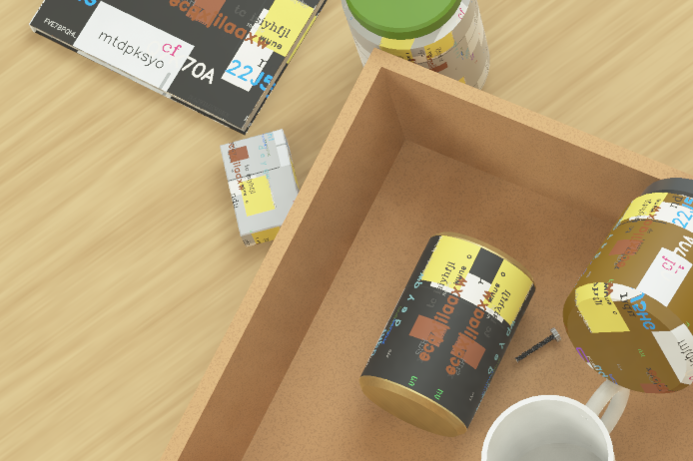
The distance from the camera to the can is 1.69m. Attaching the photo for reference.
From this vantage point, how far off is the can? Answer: 1.69m.
